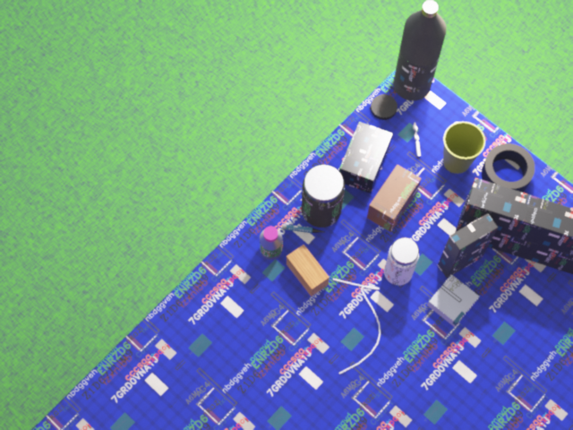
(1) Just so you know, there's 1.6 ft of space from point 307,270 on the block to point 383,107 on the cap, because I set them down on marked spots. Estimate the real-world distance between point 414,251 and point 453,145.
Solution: 1.2 ft
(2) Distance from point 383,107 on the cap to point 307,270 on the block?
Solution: 1.6 ft
